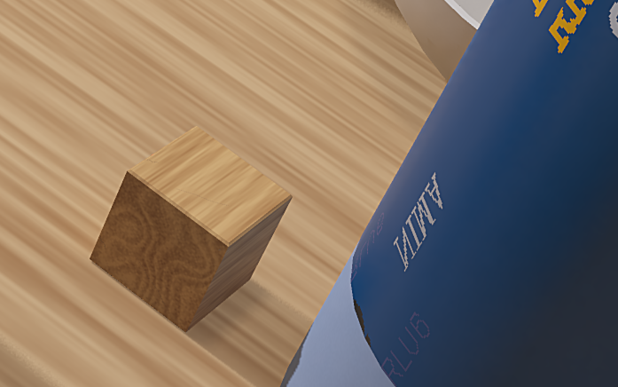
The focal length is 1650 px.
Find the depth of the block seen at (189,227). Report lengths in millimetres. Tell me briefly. Estimated at 342 millimeters.
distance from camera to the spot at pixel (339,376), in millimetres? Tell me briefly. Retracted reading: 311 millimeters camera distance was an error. It's roughly 320 millimeters from the lens.
